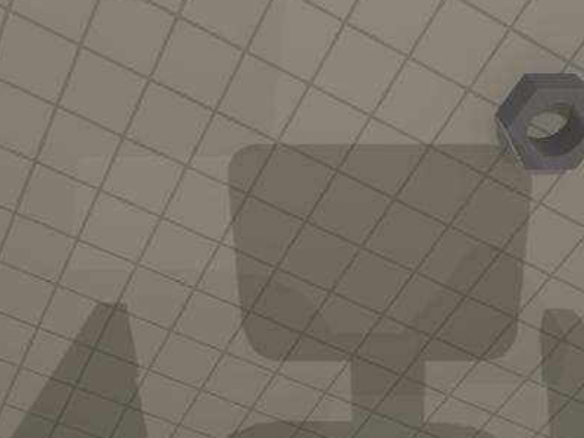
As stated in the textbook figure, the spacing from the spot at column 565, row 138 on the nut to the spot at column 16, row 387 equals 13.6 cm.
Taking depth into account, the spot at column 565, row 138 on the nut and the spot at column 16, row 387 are 13.6 cm apart.
